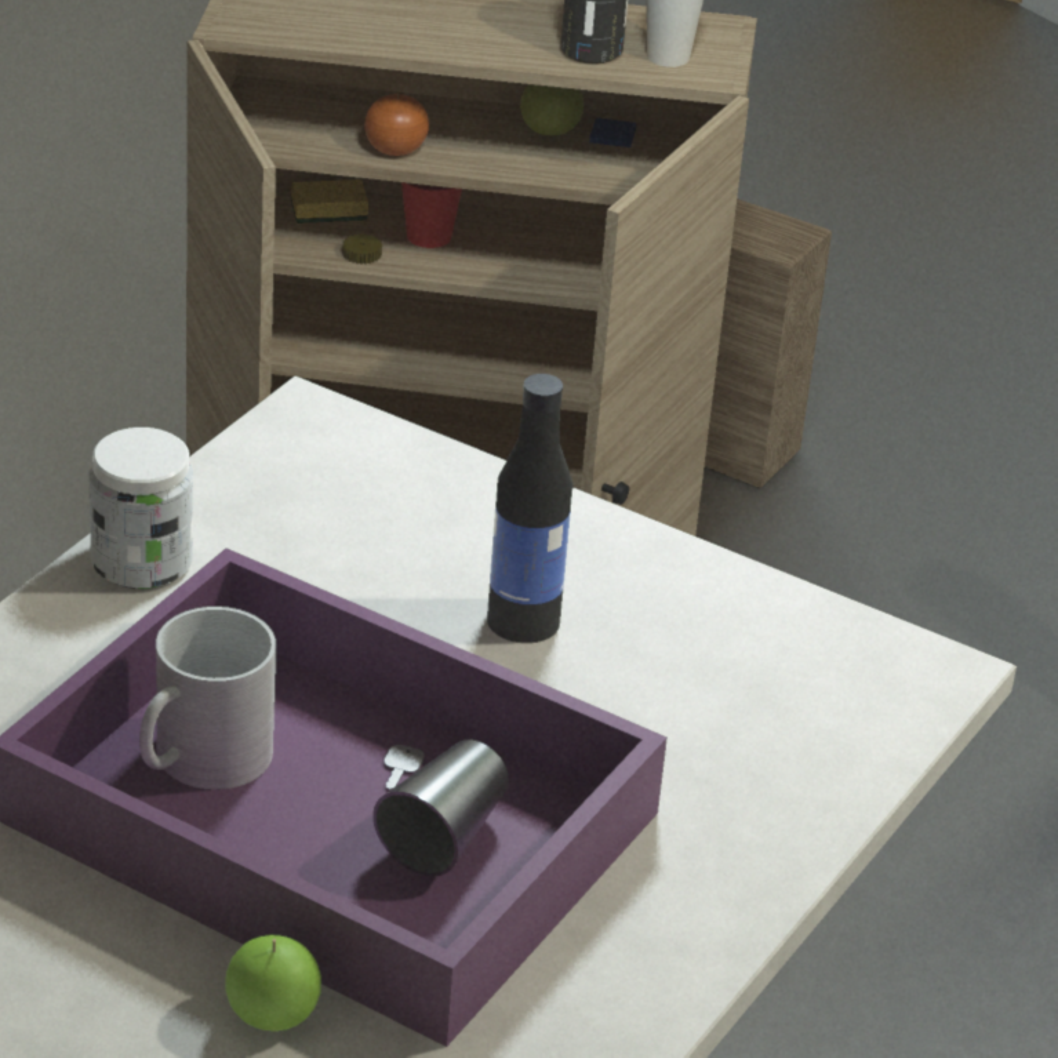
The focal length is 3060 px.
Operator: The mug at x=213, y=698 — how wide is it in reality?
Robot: 0.09 meters
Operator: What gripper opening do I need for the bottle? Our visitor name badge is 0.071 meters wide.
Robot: 0.06 meters
